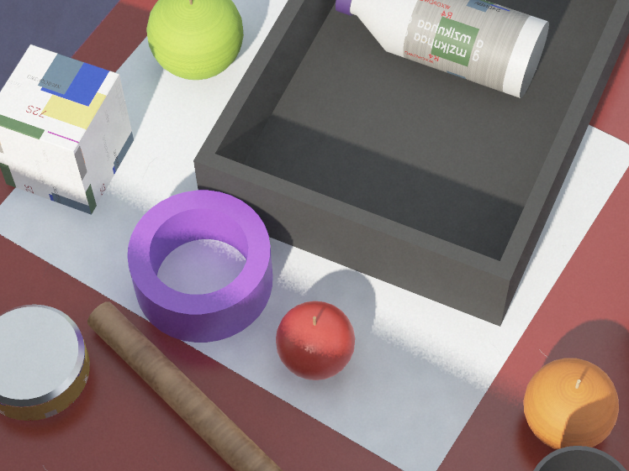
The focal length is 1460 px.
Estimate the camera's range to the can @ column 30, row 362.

Roughly 109.1 centimeters.

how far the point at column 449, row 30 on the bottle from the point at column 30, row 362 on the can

Somewhere around 43.1 centimeters.

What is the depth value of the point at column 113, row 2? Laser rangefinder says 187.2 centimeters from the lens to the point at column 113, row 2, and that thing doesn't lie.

No need to estimate: it's 187.2 centimeters.

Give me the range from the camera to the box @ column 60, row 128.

That's 112.3 centimeters.

